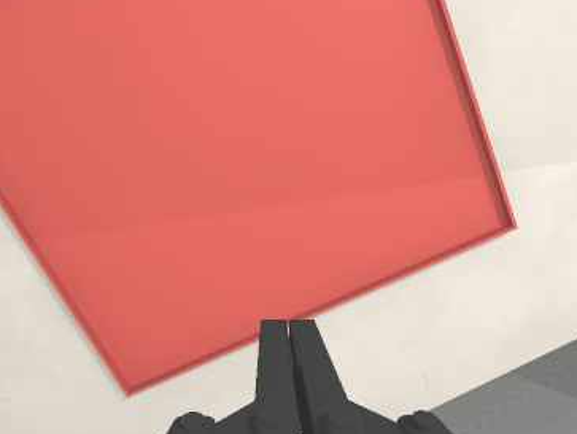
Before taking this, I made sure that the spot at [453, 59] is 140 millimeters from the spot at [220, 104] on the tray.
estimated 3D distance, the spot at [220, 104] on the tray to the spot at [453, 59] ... 140 millimeters
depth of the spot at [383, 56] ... 278 millimeters
